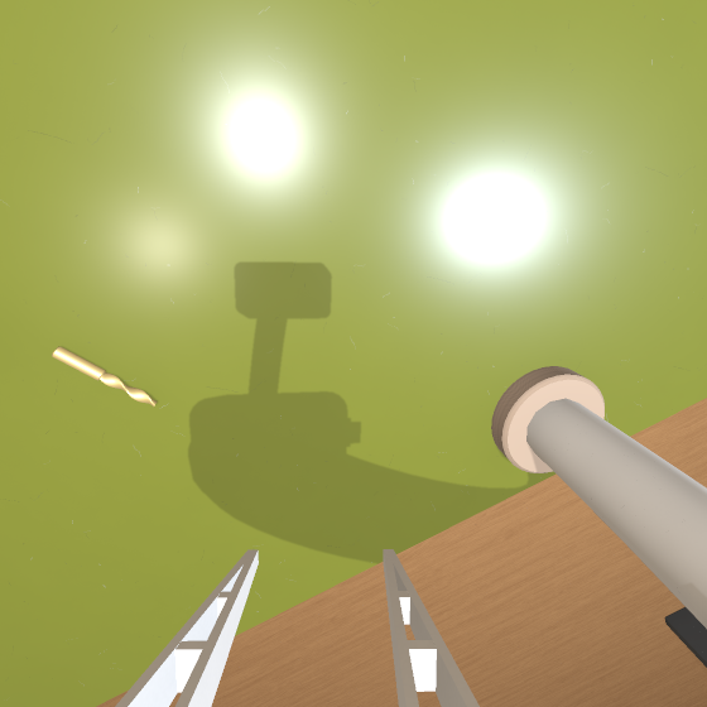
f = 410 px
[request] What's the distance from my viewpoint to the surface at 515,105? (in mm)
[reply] About 253 mm
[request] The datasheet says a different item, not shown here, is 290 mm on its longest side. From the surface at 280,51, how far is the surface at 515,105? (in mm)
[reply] About 144 mm
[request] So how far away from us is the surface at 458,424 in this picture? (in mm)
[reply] About 329 mm
